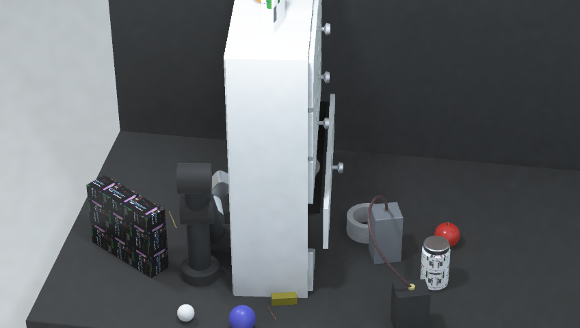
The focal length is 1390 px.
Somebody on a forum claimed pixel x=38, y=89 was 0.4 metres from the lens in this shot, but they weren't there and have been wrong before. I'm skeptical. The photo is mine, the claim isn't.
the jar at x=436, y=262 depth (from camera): 3.2 metres
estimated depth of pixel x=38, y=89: 5.3 metres
